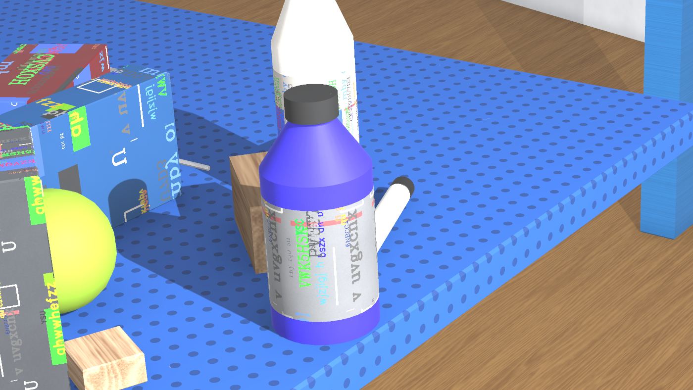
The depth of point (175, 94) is 127cm.
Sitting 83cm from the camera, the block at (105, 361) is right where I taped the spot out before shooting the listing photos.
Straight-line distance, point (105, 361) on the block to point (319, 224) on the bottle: 14cm.
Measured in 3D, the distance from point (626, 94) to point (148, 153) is 40cm.
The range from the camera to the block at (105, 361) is 83cm.
